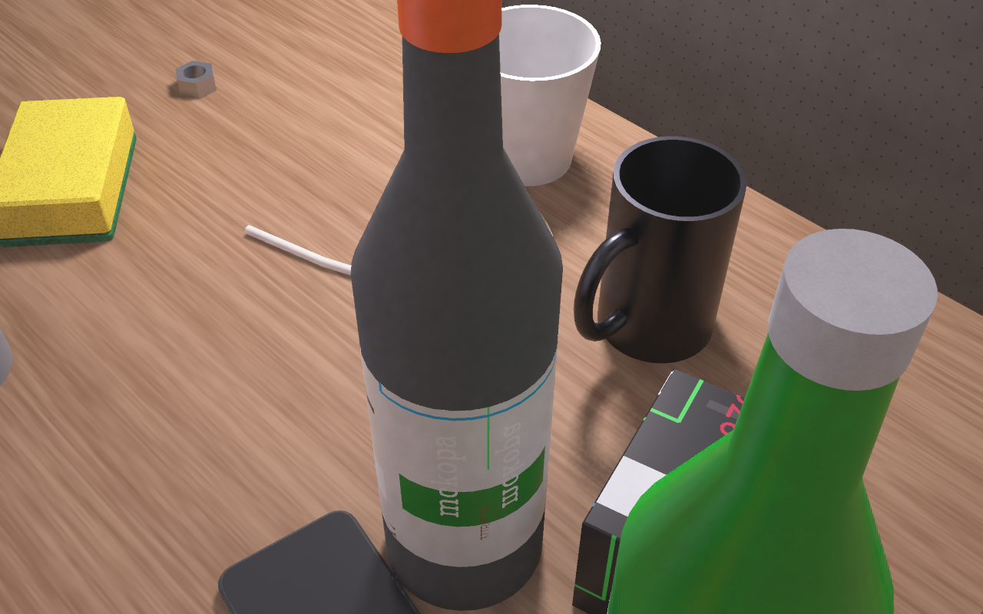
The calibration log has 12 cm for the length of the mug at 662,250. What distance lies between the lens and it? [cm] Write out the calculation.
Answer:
Real size = 12.0 cm (from the question)
Edges: (632, 357), (687, 138)
Apparent size = √((687 - 632)² + (357 - 138)²) = 226 px
Focal length ≈ 1060 px
Distance from the camera = focal length × real size / apparent size = 1060 × 12.0 / 226 = 56.3 cm
